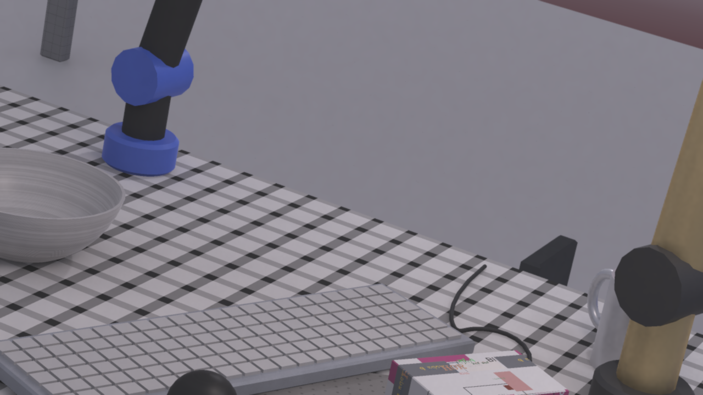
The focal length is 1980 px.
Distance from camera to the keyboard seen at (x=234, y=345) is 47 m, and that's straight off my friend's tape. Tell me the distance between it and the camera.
Roughly 1.65 m. The 47 m figure must have the wrong number or unit.
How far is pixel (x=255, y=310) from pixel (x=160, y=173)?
About 0.36 m.
